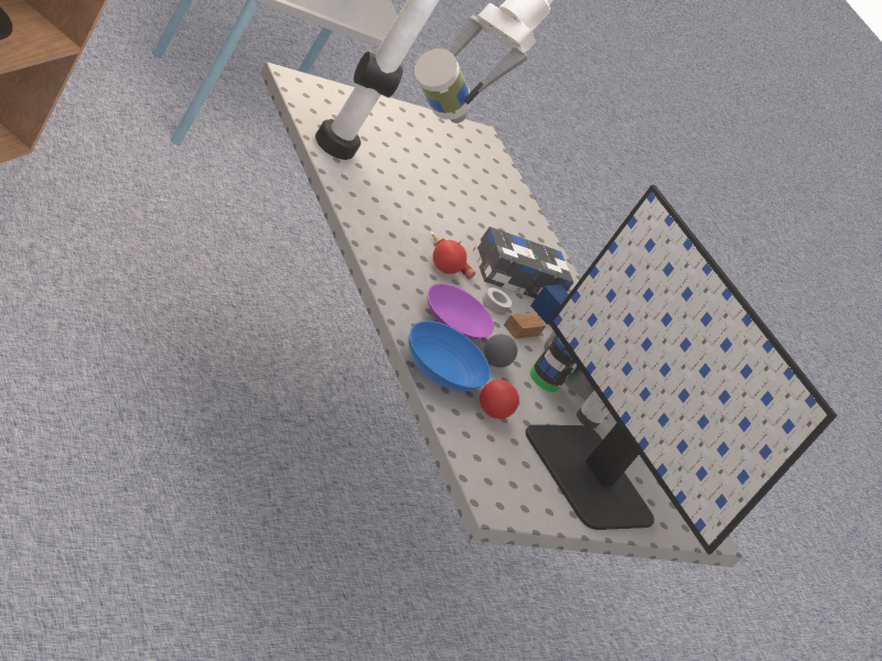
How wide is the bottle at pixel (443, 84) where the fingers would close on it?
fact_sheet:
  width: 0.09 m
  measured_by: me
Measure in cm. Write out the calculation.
Physical size ≈ 9.0 cm (given)
So the width is 9.0 cm.
